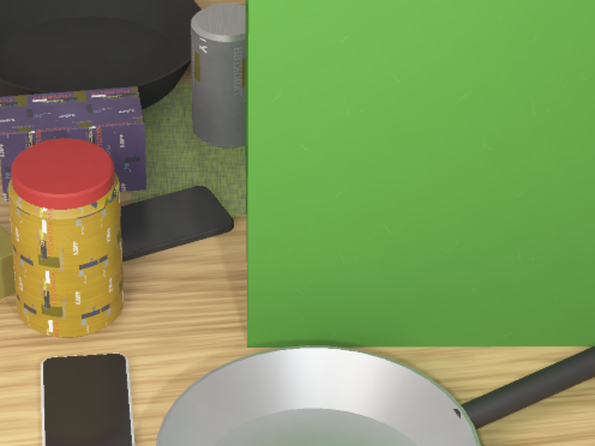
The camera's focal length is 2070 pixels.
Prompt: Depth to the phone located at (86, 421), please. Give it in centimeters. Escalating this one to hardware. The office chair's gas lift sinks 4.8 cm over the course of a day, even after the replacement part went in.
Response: 161 cm.

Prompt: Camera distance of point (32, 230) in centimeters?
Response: 163 cm.

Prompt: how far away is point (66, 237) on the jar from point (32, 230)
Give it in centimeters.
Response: 3 cm.

